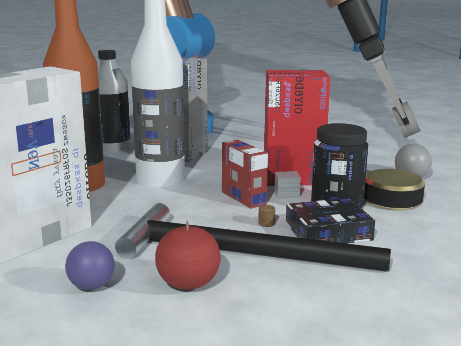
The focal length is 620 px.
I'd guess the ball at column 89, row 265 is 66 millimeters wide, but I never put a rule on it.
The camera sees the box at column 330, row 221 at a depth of 748 millimeters.
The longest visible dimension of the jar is 105 millimeters.
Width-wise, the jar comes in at 71 millimeters.
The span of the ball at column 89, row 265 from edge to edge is 49 millimeters.
